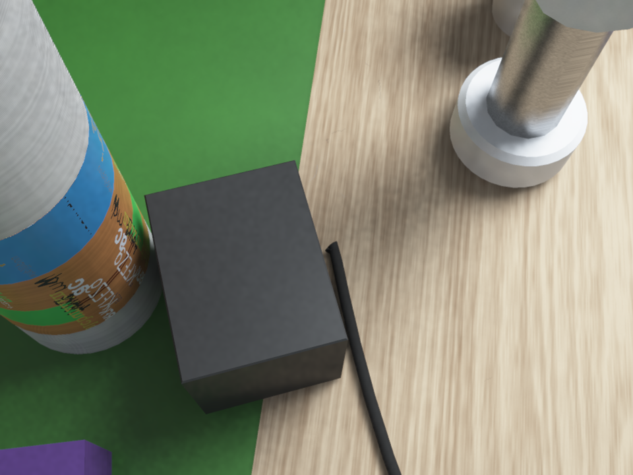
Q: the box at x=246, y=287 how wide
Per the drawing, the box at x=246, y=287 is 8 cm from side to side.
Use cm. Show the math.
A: Real span = 8.0 cm (from the question)
No estimate is needed, so the answer is 8.0 cm.
